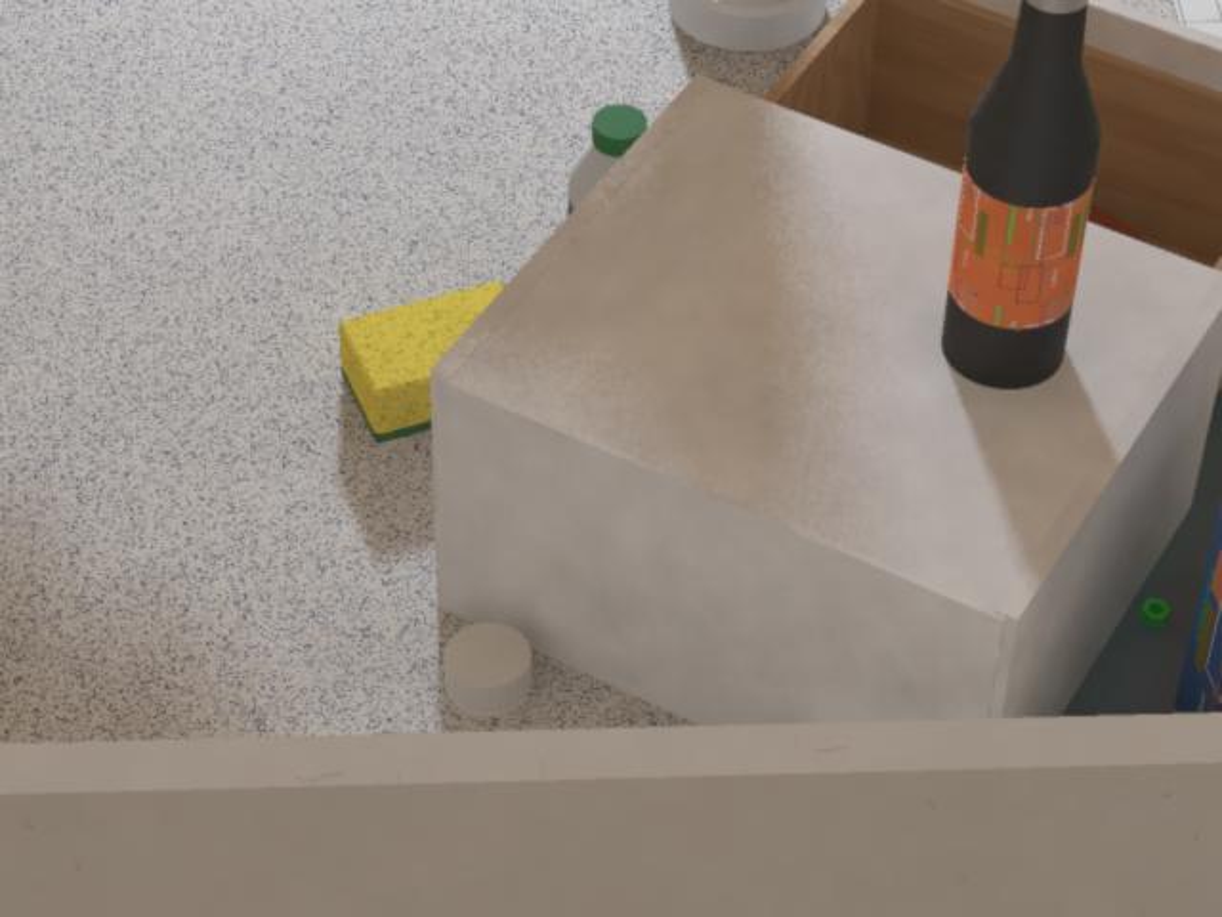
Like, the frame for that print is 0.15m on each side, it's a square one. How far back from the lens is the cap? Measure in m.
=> The cap sits 1.6m from the camera.
